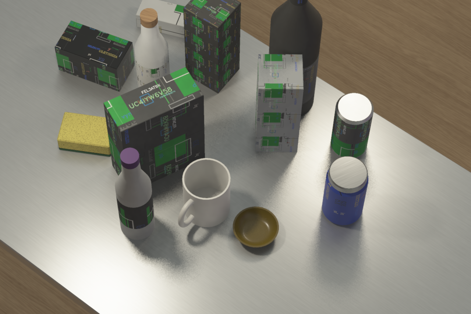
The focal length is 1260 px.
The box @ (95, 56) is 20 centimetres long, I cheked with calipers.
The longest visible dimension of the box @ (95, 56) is 20 centimetres.
